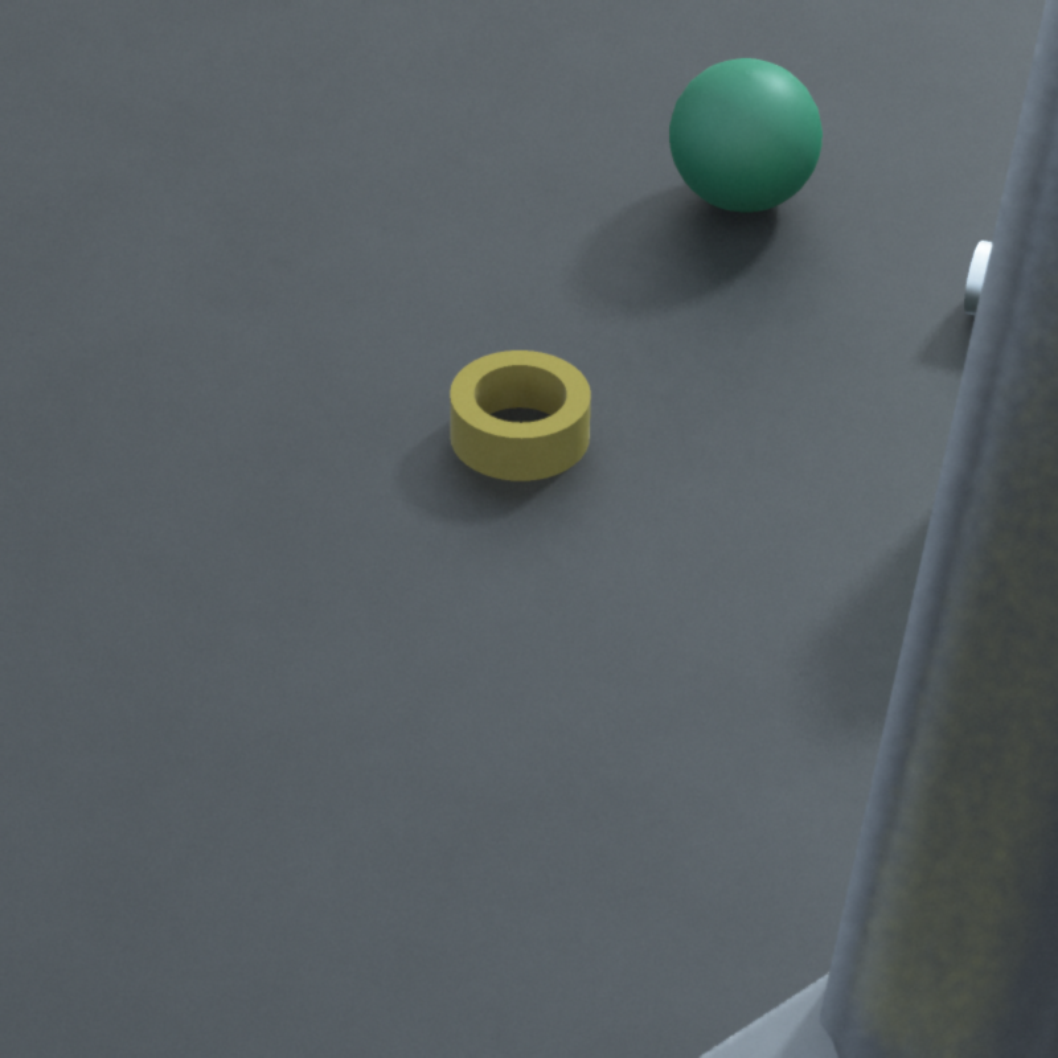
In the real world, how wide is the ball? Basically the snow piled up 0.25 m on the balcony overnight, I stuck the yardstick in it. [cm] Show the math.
Distance from the camera: about 157.3 cm
Endpoints: (669, 134), (821, 134)
Apparent span = 821 - 669 = 152 px
Focal length: about 4290 px
Physical span = distance from the camera * apparent span / focal length = 157.3 * 152 / 4290 = 5.6 cm
